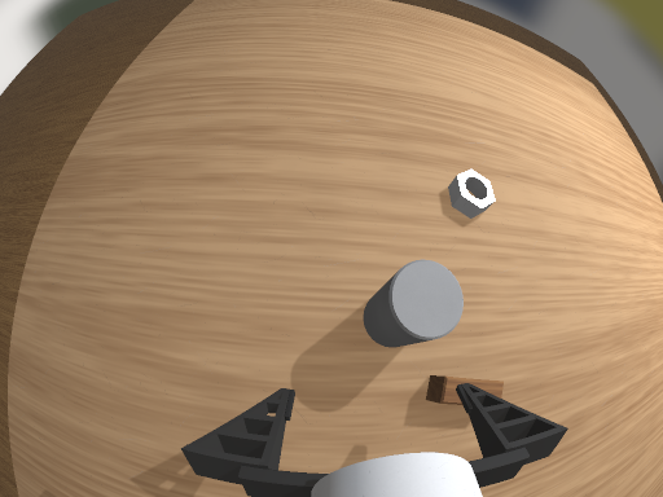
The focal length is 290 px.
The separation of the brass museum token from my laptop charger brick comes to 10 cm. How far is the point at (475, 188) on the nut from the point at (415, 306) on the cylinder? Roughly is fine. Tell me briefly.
Around 17 cm, point to point.
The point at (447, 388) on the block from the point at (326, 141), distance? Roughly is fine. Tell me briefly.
About 24 cm, straight-line.
